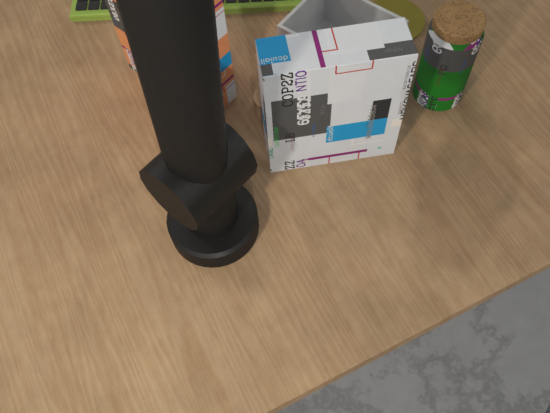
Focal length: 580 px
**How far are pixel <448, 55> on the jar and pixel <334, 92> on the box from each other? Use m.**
The distance is about 0.162 meters.

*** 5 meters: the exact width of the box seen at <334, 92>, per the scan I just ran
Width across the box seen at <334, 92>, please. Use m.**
Roughly 0.164 meters. The 5 meters figure must have the wrong number or unit.

